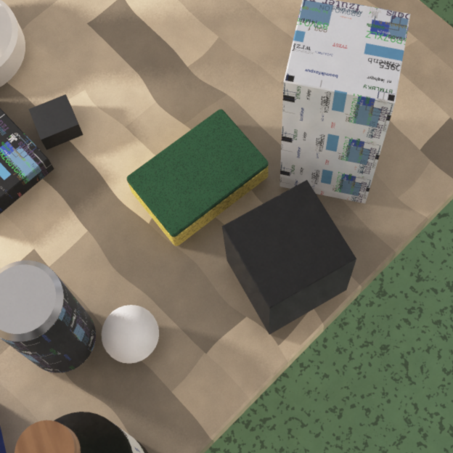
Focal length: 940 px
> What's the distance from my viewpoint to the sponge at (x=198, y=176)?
74.7 cm.
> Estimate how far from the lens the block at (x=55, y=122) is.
77.5 cm.
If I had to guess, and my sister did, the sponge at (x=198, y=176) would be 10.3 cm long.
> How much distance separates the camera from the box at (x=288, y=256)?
65.9 cm.
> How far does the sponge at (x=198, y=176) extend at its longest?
10 cm.
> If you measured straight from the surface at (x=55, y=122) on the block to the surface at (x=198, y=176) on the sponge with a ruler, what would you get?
13.1 cm.
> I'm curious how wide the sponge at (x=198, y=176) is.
6.8 cm.
